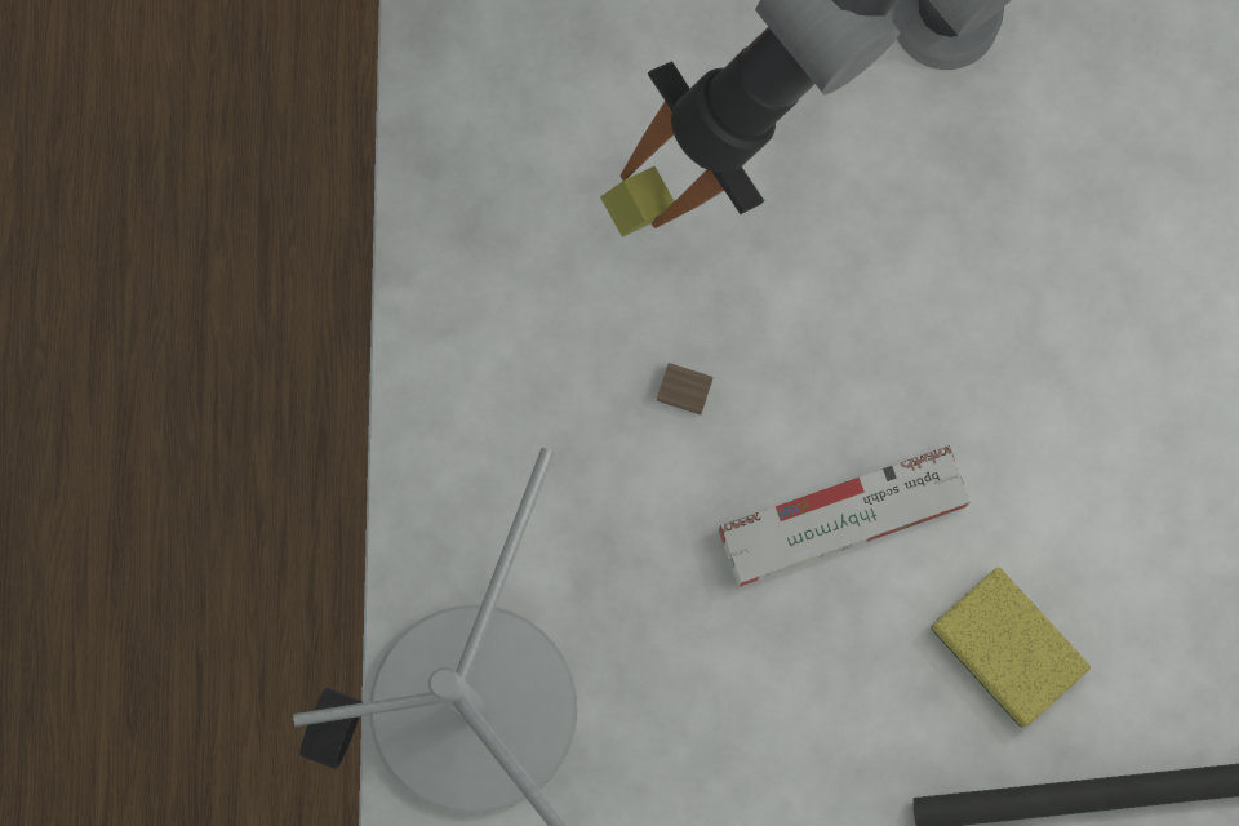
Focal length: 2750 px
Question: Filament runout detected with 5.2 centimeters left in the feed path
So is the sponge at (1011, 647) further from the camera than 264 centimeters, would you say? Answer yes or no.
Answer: no

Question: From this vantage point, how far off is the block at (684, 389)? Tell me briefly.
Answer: The z-distance from the camera to the block at (684, 389) is 214 centimeters.

